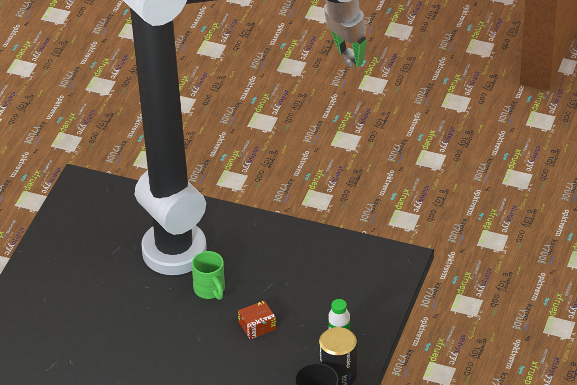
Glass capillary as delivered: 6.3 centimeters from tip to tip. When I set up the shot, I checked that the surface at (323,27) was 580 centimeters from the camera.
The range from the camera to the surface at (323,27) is 580 centimeters.
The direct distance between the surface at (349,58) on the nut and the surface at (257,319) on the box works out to 50 centimeters.
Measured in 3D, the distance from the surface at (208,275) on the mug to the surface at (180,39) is 178 centimeters.
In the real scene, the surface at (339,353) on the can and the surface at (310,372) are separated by 6 centimeters, point to point.
